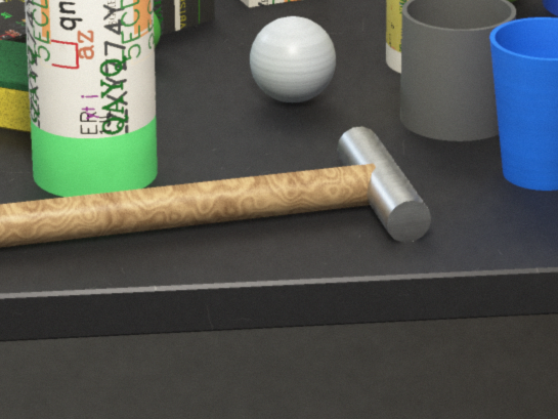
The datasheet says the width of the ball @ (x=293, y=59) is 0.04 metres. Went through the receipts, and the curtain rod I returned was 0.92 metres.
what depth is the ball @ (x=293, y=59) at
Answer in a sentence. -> The camera is 1.12 metres from the ball @ (x=293, y=59).
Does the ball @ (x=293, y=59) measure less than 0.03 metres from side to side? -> No.
